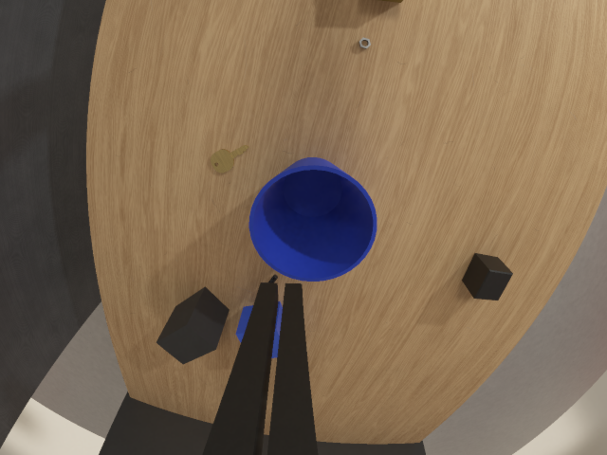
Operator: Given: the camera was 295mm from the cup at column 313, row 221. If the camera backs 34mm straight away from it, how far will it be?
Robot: 329mm
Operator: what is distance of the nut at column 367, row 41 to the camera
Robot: 226mm
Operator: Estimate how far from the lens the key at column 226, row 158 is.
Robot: 278mm
